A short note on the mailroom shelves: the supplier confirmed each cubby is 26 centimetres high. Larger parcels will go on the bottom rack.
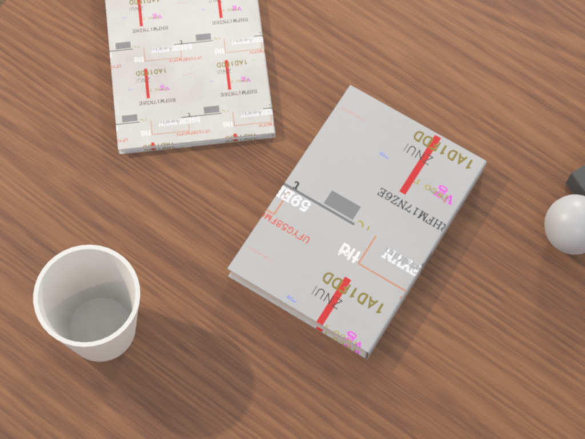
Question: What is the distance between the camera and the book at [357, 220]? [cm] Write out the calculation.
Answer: Physical size ≈ 18.5 cm
Edge pixels: (296, 316), (415, 121)
Size in the image = sqrt((415 - 296)^2 + (316 - 121)^2) = 228 px
Focal length ≈ 1350 px
Distance = focal length * physical size / size in the image = 1350 * 18.5 / 228 = 109.5 cm
